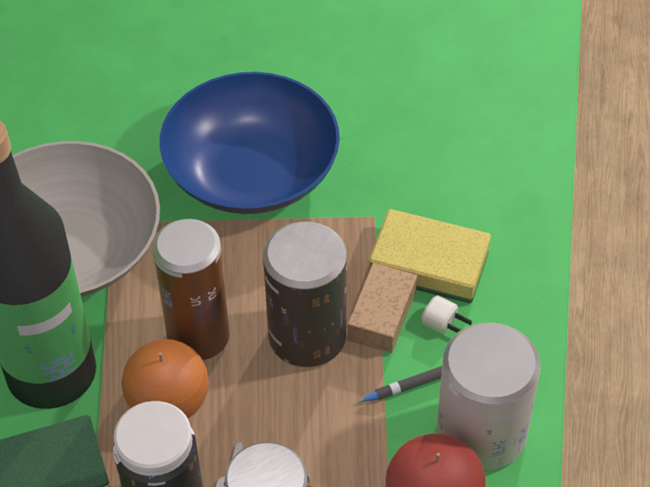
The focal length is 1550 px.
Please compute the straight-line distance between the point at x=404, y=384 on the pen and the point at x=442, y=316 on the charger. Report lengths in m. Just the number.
0.071

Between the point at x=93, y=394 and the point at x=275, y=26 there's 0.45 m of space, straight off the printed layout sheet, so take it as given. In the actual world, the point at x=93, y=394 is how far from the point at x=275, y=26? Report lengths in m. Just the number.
0.45

